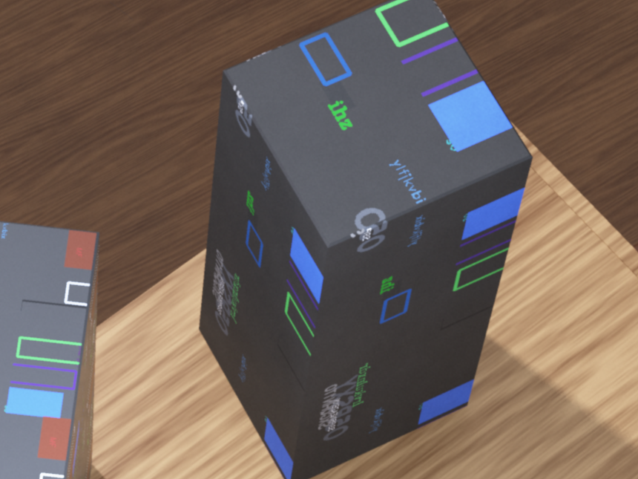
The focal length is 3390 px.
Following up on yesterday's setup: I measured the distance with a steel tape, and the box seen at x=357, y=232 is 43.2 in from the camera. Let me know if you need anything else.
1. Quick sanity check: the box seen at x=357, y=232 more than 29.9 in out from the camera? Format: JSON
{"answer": true}
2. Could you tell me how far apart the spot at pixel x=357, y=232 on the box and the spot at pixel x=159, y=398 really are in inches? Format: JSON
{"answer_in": 8.1}
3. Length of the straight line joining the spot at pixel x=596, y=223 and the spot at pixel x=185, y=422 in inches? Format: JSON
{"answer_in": 7.2}
